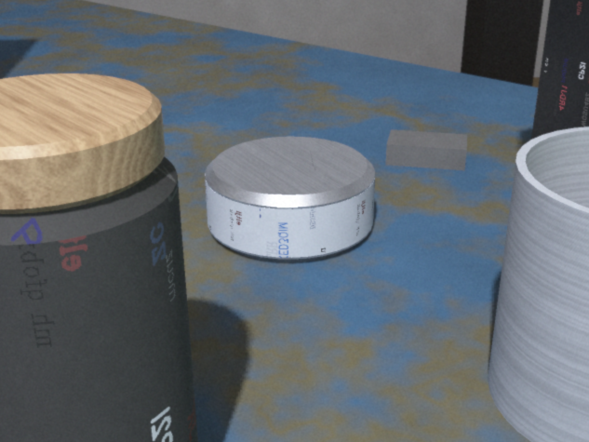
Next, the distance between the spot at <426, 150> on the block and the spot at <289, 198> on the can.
144 millimeters
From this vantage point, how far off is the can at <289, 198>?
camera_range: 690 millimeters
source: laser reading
690 millimeters
